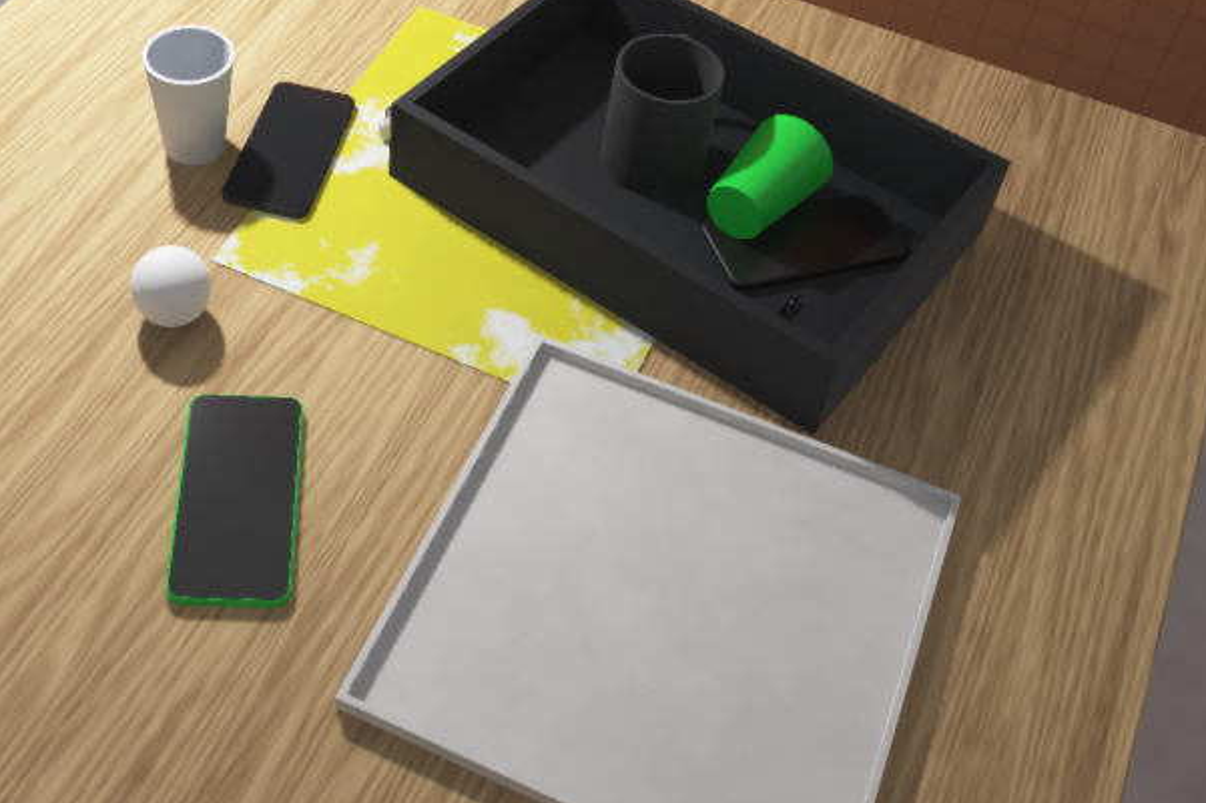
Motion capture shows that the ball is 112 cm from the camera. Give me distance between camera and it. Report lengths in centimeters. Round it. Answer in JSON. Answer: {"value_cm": 112}
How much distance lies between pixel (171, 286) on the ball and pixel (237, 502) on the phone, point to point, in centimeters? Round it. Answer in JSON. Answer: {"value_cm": 16}
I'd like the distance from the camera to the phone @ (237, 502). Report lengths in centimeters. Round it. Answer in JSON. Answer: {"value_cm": 105}
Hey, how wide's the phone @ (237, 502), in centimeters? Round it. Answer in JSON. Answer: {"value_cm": 8}
